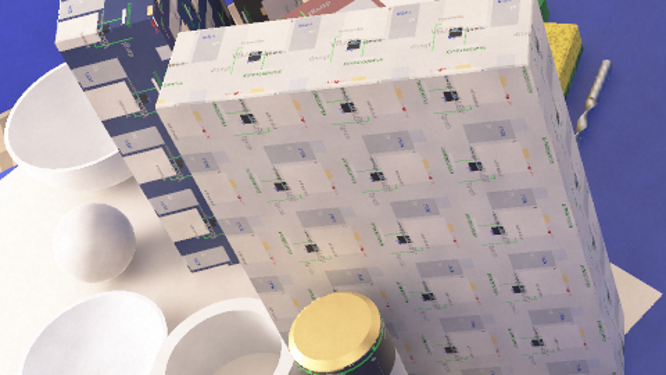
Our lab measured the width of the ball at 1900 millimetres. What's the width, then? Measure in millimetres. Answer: That 1900 millimetres doesn't fit this picture. I'd estimate 55 millimetres.
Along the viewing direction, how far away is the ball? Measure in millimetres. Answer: I'd say 1026 millimetres.
